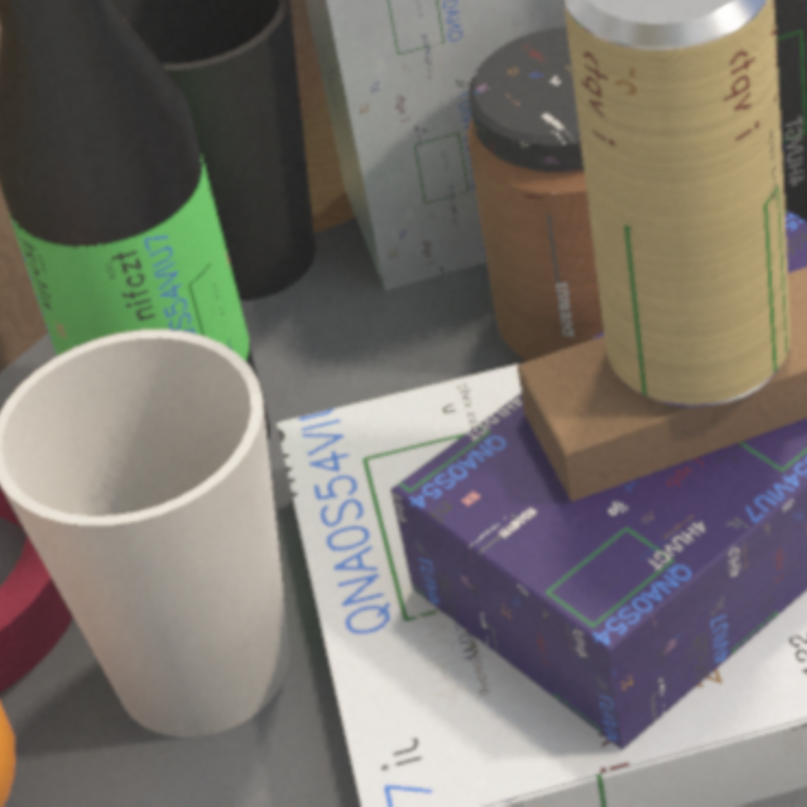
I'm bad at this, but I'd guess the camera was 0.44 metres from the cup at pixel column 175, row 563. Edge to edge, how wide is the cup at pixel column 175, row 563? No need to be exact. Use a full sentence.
Measured across, the cup at pixel column 175, row 563 comes to 0.07 metres.

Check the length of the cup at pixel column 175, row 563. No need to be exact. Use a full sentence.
The true length of the cup at pixel column 175, row 563, not its pixel size, is 0.12 metres.

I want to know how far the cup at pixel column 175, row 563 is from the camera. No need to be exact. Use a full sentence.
Measured from the camera, the cup at pixel column 175, row 563 is 0.68 metres away.

